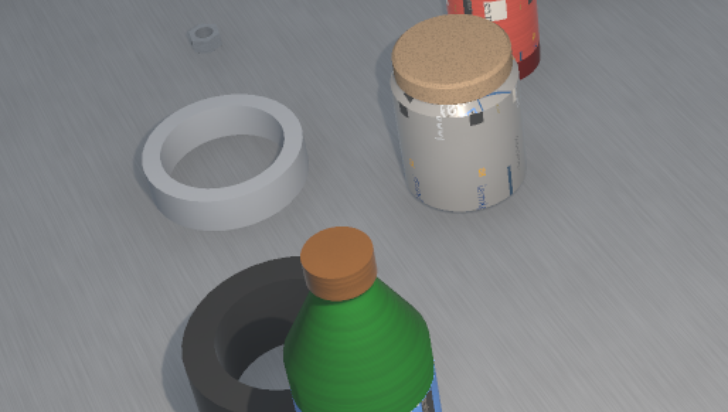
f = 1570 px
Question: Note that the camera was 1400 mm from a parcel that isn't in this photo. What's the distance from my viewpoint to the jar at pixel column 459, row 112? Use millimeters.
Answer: 866 mm.

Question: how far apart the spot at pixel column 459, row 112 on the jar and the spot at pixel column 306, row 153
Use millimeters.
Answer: 135 mm.

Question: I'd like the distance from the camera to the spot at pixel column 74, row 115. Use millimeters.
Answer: 1040 mm.

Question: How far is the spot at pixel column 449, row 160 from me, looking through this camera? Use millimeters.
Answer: 889 mm.

